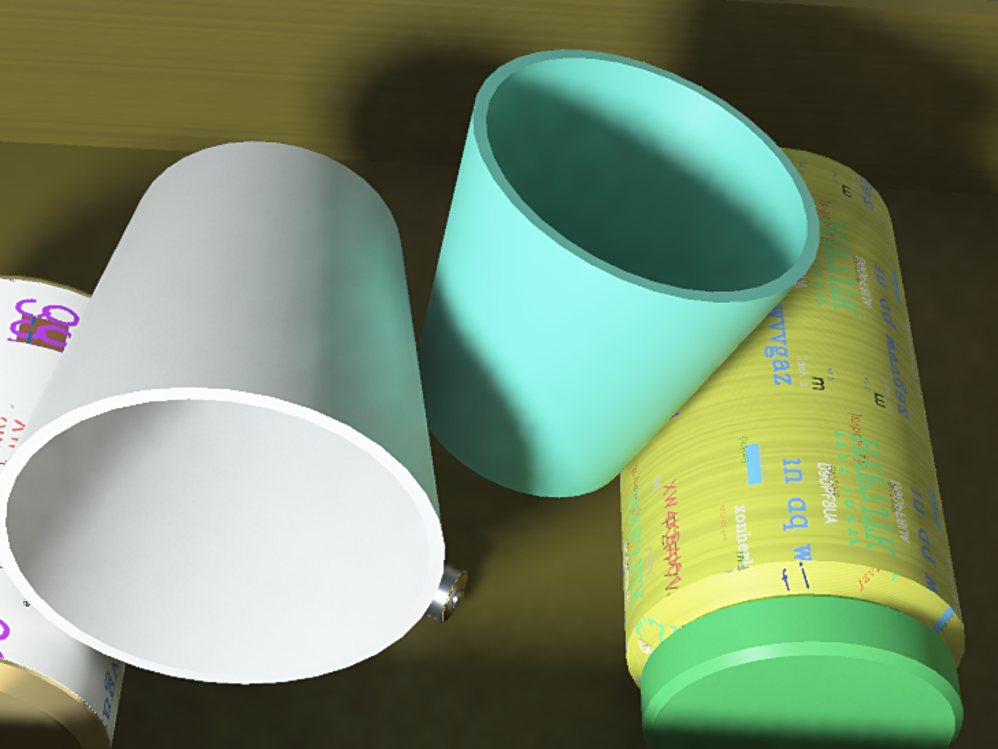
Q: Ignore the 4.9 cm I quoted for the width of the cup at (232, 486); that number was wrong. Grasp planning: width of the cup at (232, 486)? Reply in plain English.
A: The cup at (232, 486) measures 8.4 cm across.
